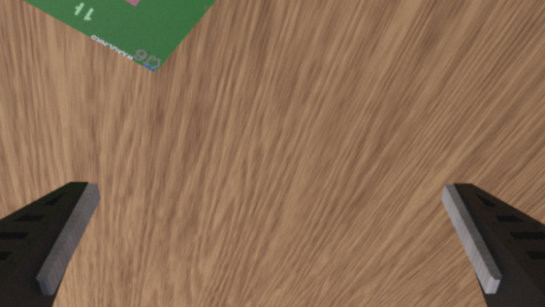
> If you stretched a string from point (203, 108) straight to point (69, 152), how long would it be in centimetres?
7.6
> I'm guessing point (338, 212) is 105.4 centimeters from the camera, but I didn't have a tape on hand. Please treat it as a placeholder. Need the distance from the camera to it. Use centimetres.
30.8
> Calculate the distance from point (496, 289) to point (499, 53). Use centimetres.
17.1
